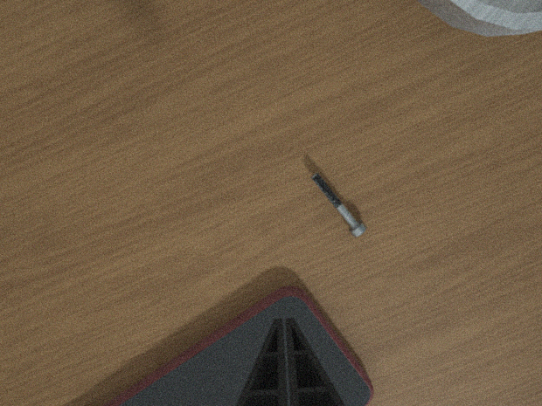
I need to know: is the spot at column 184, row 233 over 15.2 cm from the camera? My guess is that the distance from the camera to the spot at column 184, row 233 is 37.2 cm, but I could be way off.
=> yes
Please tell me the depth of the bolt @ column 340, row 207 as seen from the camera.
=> 19.4 cm
